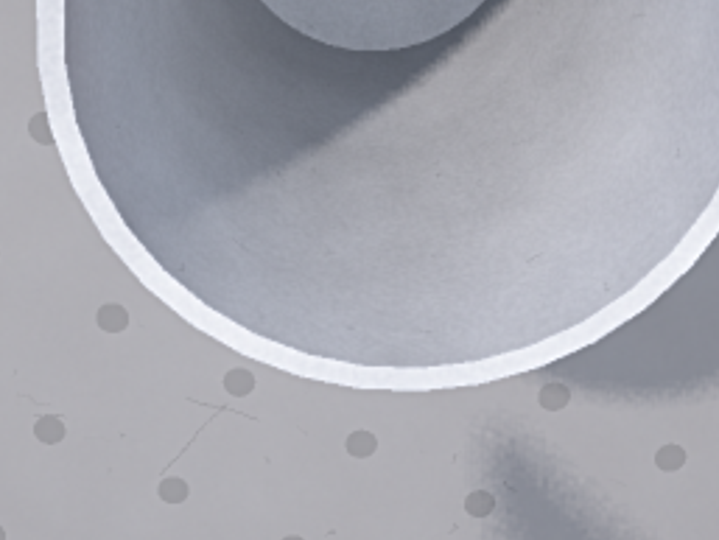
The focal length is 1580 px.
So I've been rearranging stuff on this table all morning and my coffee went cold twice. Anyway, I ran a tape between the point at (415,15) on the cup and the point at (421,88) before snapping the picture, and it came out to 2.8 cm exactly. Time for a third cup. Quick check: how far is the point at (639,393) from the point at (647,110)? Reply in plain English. It comes to 15.2 cm.
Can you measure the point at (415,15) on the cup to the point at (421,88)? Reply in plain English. Straight line: 2.8 cm.
